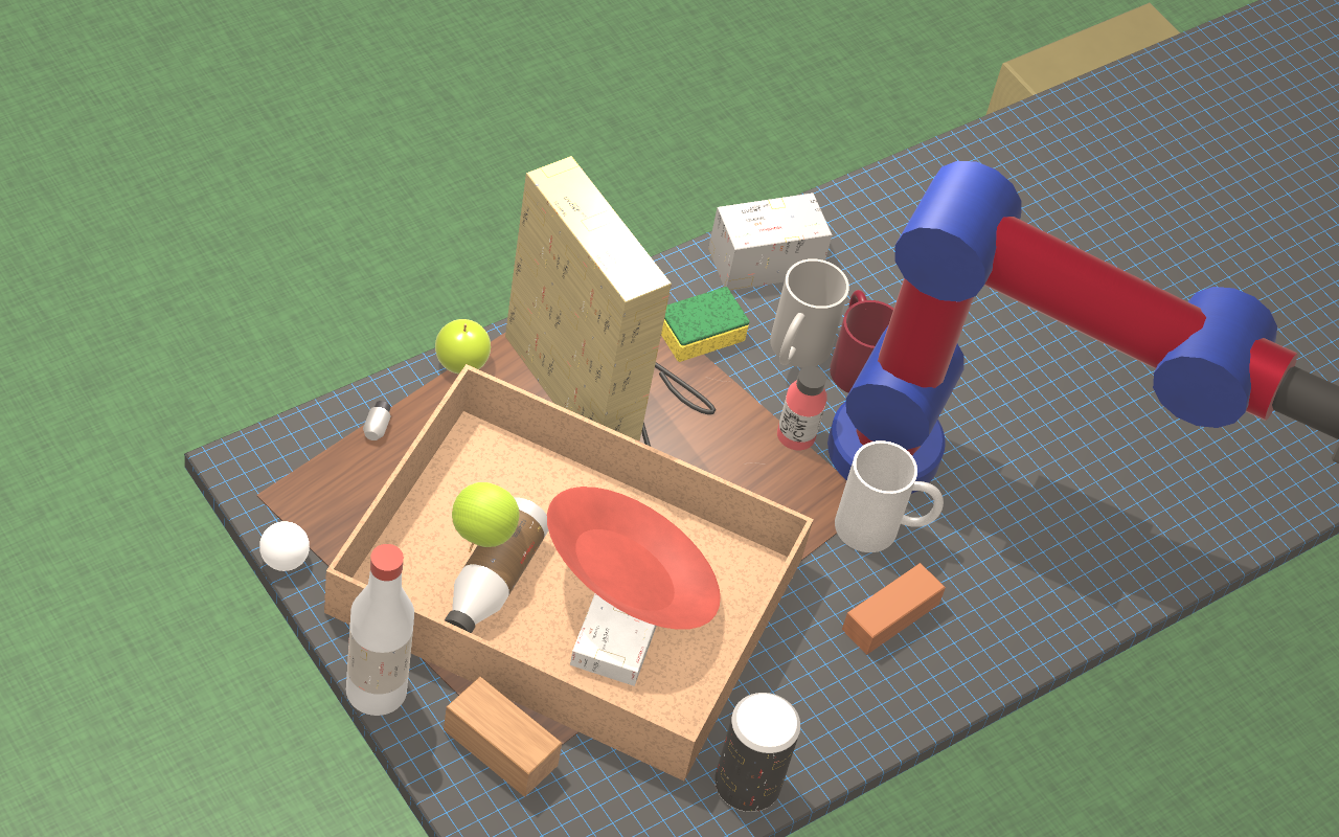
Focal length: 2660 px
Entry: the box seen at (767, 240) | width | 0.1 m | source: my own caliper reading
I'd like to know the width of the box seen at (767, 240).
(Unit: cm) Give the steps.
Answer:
Physical size = 10.0 cm, as given
Answer: 10.0 cm
